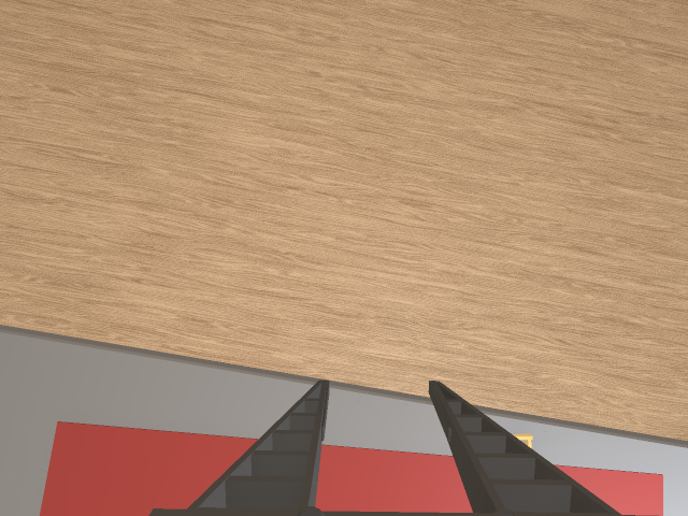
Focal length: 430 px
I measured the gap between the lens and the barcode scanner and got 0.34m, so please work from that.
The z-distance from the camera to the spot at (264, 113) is 1.32m.
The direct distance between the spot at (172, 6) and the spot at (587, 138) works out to 1.37m.
